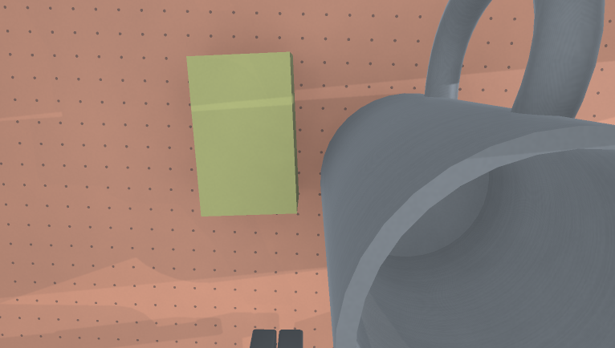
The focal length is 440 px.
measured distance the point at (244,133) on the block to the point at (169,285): 79 millimeters
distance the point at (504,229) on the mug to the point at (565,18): 94 millimeters
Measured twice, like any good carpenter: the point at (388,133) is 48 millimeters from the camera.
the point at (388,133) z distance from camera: 48 millimeters
